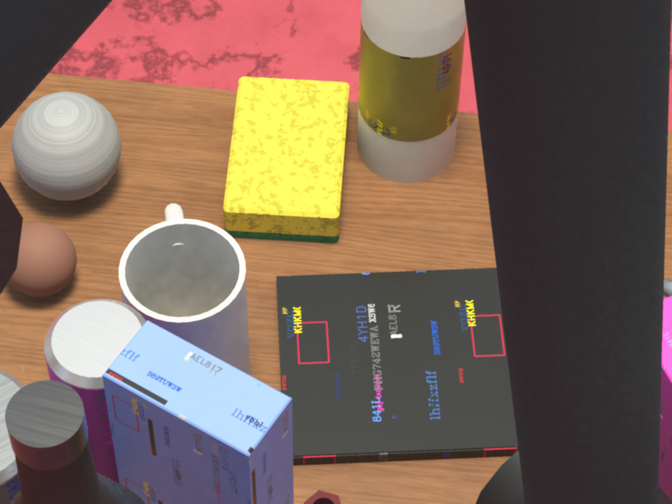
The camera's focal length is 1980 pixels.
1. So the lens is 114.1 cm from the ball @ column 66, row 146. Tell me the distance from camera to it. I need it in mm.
1141mm
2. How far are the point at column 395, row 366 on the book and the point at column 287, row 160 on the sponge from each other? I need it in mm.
Around 148mm
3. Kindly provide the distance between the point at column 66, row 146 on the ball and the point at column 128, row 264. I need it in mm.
Around 134mm
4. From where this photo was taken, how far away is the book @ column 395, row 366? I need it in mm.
Around 1112mm
